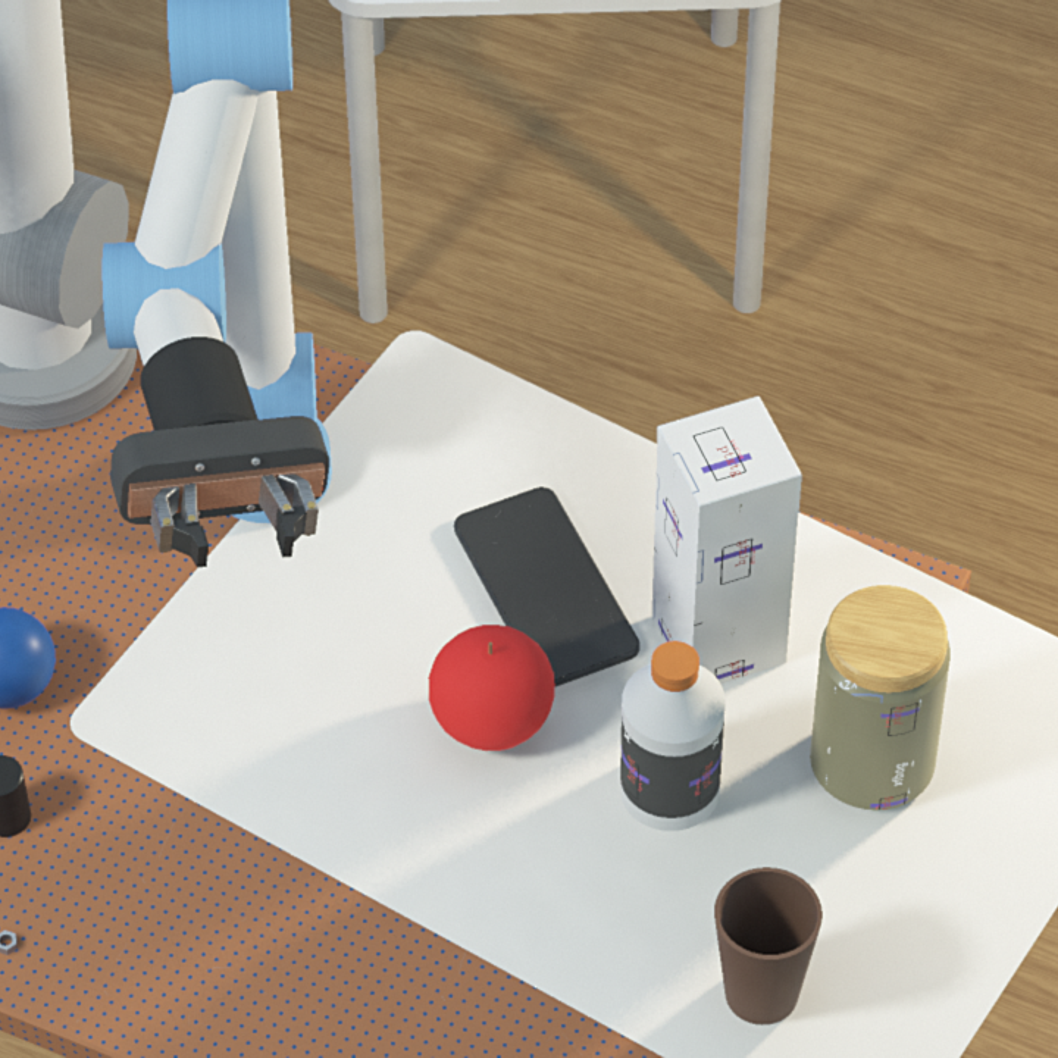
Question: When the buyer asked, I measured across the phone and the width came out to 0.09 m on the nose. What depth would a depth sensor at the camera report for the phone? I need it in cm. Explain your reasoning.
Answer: Actual size = 9.0 cm, as given
Edge pixels: (498, 613), (593, 559)
Size in pixels = sqrt((593 - 498)^2 + (613 - 559)^2) = 109 px
Focal length ≈ 3840 px
Distance from the camera = focal length * actual size / size in pixels = 3840 * 9.0 / 109 = 317.1 cm
